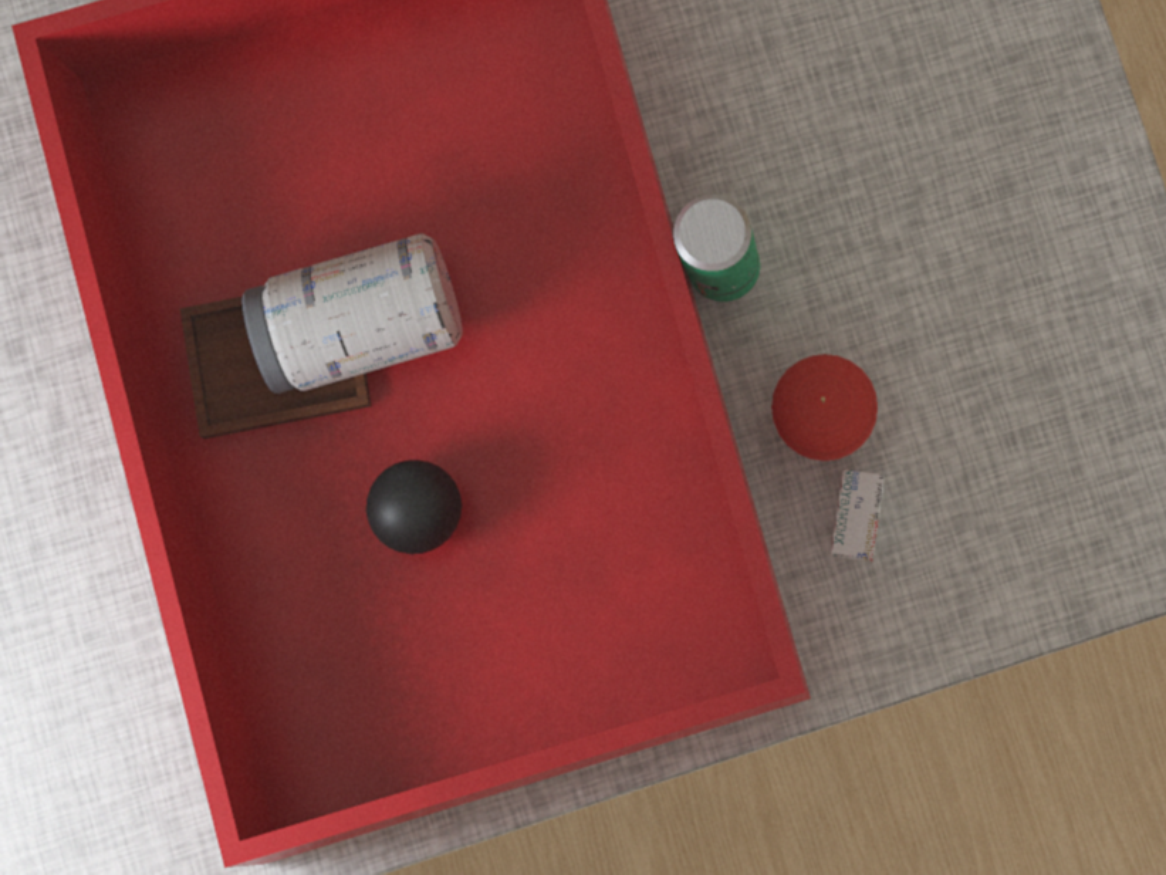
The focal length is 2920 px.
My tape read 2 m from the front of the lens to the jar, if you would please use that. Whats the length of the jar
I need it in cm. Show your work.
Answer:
Distance from the camera = 200.0 cm (as stated)
Endpoints: (252, 344), (451, 285)
Apparent size = √((451 - 252)² + (344 - 285)²) = 208 px
True size = distance from the camera × apparent size / focal length = 200.0 × 208 / 2920 = 14.2 cm
